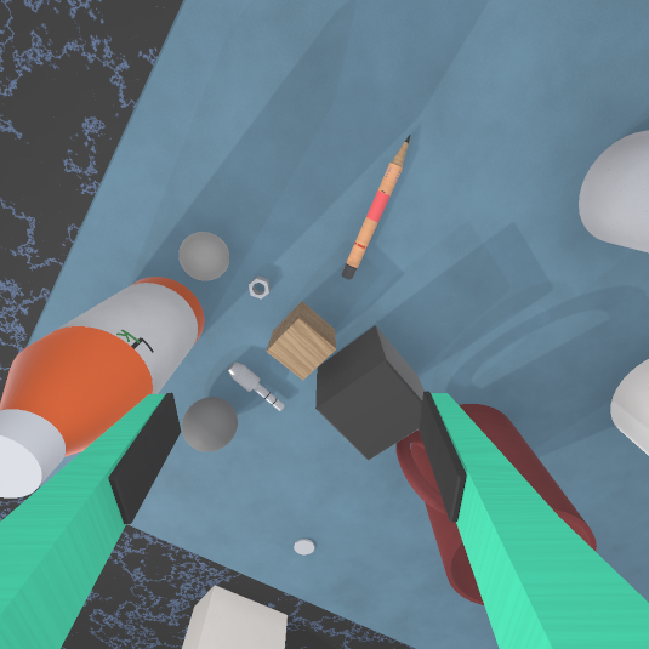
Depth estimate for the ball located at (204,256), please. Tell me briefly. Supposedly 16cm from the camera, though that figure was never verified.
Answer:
Somewhere near 22cm.
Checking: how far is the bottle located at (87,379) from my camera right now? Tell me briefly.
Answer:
15cm, roughly.
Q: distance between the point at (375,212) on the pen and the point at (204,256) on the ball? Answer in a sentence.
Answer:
I get 11cm.
